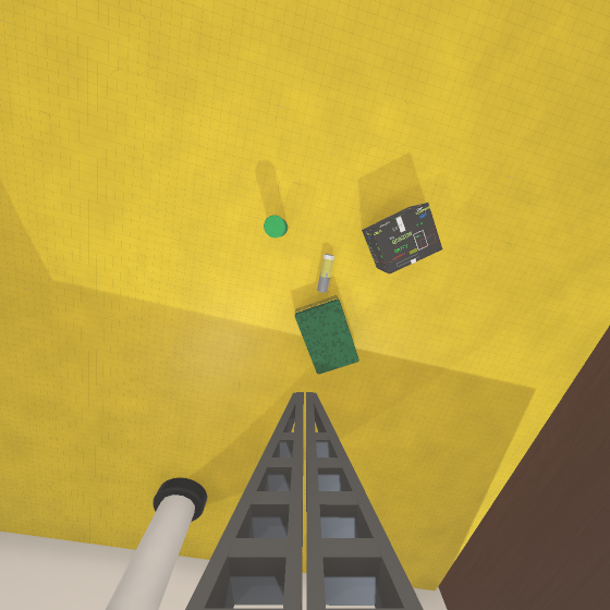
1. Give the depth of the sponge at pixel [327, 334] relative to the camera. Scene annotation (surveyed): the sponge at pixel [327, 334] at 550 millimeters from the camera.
Using the given value, 550 millimeters.
